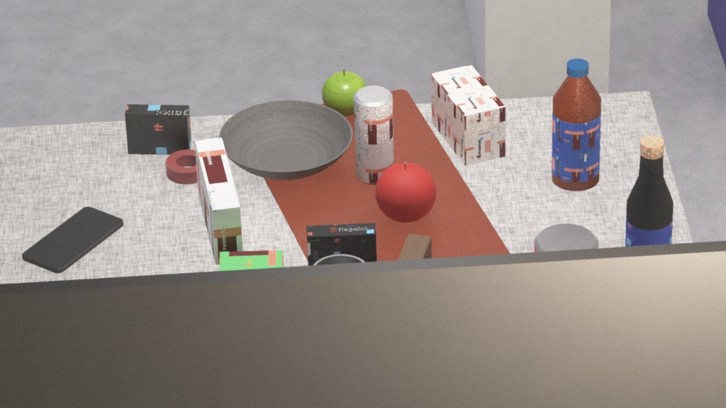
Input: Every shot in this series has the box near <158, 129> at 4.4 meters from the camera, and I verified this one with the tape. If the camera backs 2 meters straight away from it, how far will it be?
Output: 6.4 meters.
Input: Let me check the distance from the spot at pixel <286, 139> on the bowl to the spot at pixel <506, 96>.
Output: 1.86 meters.
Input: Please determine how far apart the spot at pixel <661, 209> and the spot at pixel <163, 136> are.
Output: 0.83 meters.
